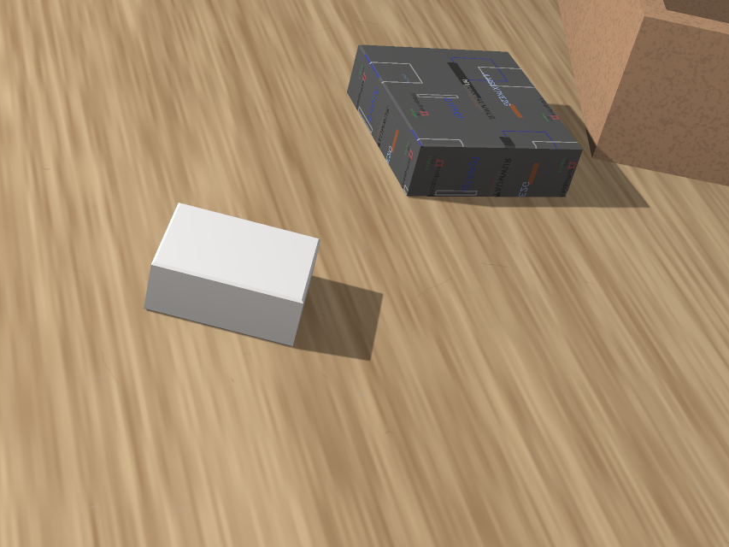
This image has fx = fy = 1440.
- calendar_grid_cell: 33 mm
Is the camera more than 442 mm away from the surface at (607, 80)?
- yep
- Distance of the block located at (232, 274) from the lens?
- 505 mm
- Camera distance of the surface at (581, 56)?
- 739 mm
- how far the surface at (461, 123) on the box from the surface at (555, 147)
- 42 mm
